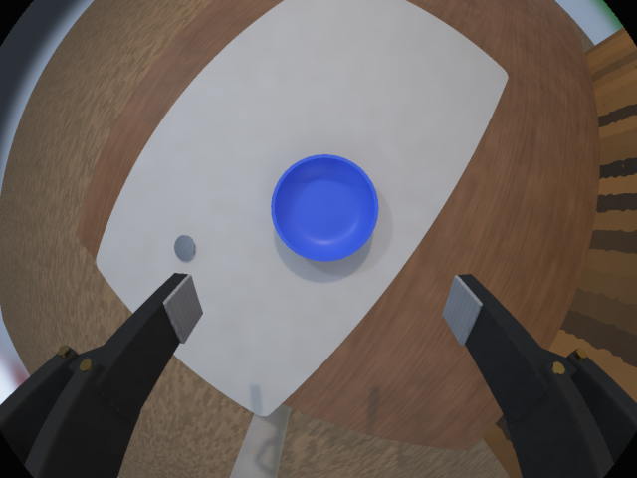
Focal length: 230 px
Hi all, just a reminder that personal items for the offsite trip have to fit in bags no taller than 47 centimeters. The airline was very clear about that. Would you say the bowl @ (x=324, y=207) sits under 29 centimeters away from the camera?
yes
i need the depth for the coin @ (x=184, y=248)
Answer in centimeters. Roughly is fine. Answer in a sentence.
In camera coordinates, the coin @ (x=184, y=248) has a depth of 20 centimeters.
